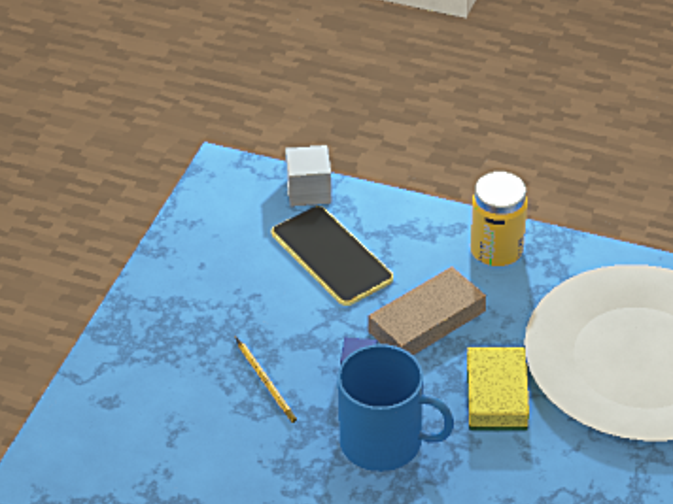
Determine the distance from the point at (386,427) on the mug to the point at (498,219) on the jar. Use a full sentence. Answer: The vector from the point at (386,427) on the mug to the point at (498,219) on the jar has a length of 0.3 metres.
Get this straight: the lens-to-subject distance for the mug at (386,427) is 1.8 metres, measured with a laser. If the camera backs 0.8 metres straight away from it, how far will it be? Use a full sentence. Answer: That comes to 2.6 metres.
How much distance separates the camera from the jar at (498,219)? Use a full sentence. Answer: Measured from the camera, the jar at (498,219) is 2 metres away.
